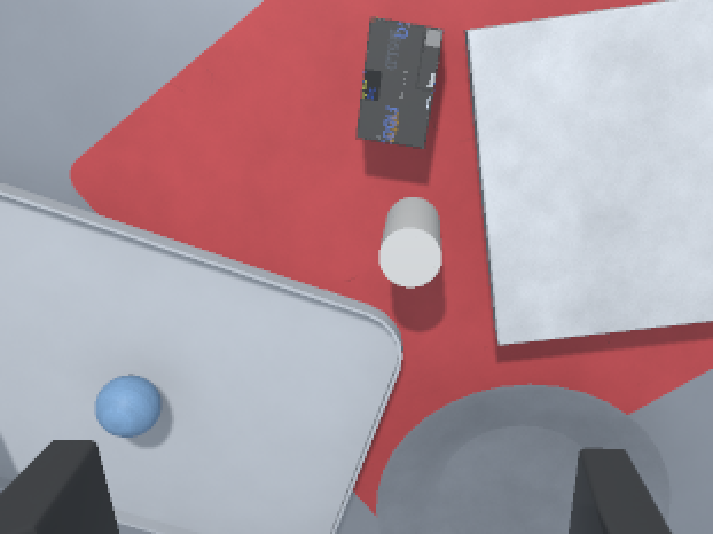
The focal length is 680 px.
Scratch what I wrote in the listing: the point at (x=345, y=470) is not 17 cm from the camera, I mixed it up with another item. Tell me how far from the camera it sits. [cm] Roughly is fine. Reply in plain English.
The point at (x=345, y=470) sits 51 cm from the camera.
